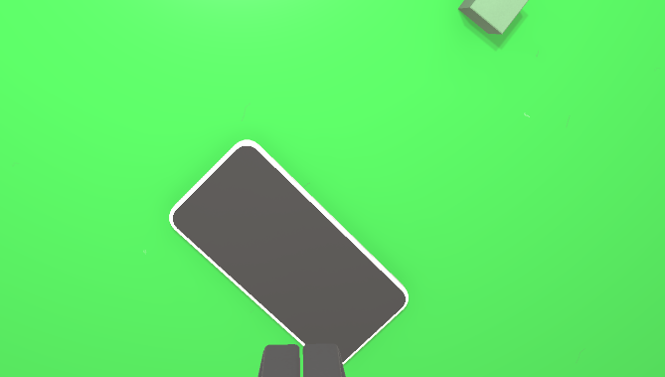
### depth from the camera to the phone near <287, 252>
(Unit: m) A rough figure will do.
0.37

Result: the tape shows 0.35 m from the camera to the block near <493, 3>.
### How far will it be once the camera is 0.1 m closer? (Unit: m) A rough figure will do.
0.25

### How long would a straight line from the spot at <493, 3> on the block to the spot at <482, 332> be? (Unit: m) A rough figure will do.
0.21

